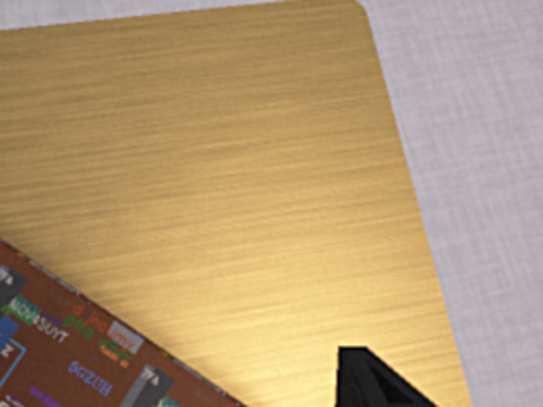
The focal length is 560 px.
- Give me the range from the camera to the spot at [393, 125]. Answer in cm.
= 29.8
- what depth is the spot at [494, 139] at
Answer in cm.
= 31
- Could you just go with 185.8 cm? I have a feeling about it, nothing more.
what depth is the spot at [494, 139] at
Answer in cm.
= 31
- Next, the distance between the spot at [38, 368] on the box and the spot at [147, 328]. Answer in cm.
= 5.1
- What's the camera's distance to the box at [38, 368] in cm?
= 21.7
